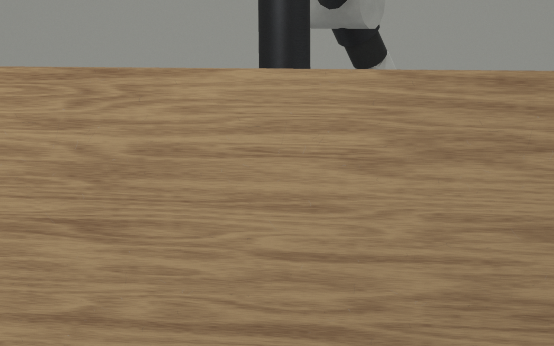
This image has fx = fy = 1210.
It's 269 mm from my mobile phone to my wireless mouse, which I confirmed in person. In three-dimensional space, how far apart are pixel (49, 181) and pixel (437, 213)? 307 mm.
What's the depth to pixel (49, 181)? 958 mm.
